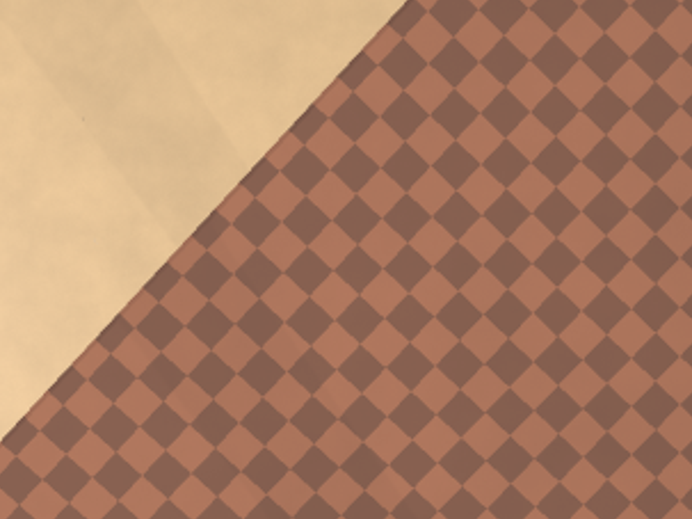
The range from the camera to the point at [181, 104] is 122 centimetres.
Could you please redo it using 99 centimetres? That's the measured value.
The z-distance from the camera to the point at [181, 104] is 99 centimetres.
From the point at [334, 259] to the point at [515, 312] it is 6 centimetres.
